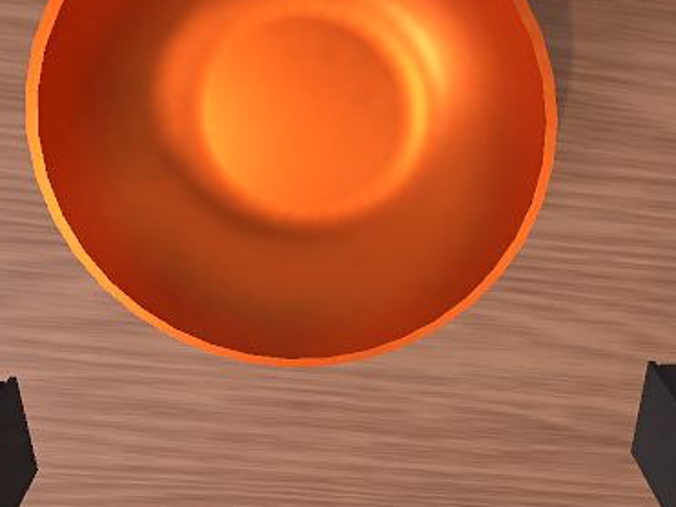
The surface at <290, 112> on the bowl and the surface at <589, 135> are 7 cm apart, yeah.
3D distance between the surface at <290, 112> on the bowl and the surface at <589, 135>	7 cm
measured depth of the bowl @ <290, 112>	16 cm
